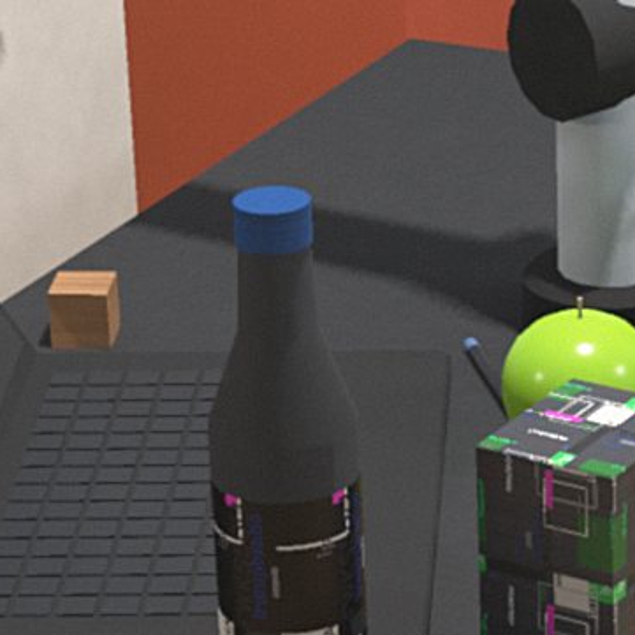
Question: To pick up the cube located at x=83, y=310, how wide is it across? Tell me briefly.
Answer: 0.04 meters wide.

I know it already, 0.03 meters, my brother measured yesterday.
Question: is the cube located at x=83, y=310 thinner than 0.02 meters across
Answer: no

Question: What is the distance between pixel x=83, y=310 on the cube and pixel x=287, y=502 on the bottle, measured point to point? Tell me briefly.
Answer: 0.39 meters

